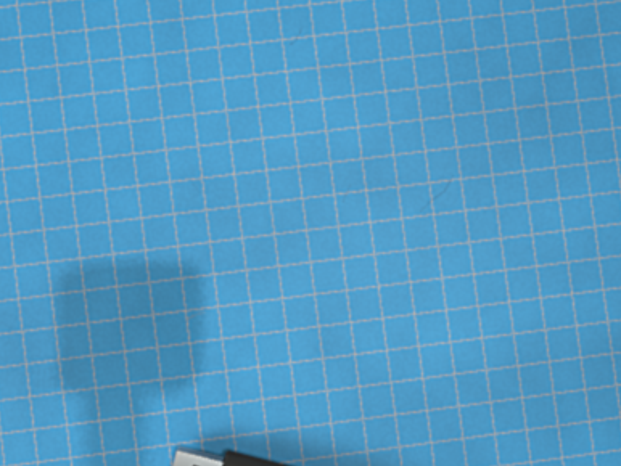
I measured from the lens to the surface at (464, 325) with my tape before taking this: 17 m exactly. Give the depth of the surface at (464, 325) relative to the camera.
Roughly 16.9 centimetres. The 17 m figure must have the wrong number or unit.

